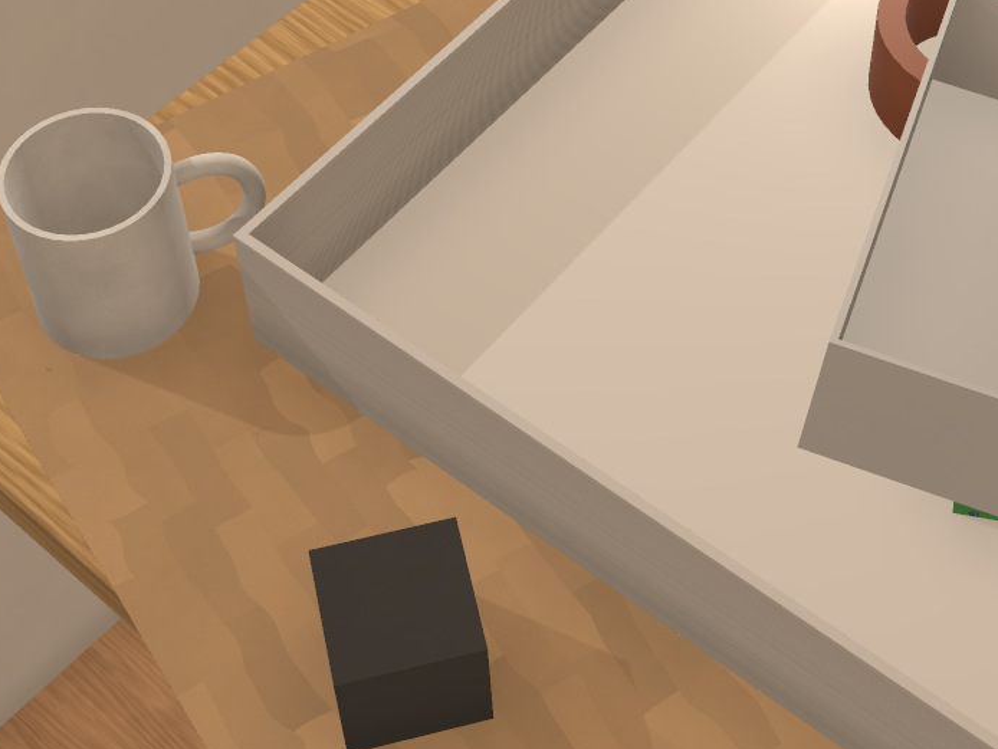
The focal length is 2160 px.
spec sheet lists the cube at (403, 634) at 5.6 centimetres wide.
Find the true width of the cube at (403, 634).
5.6 centimetres
